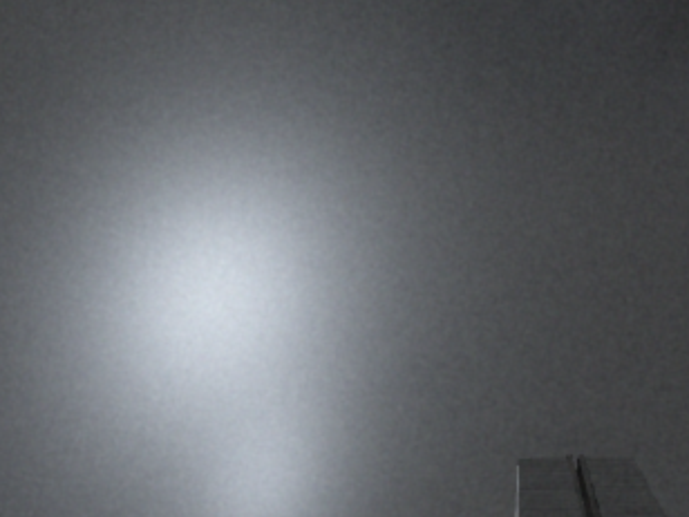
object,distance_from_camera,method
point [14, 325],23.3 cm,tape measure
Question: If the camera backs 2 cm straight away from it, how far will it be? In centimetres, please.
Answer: 25.3 cm.

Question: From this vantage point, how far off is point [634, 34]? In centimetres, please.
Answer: 17.8 cm.

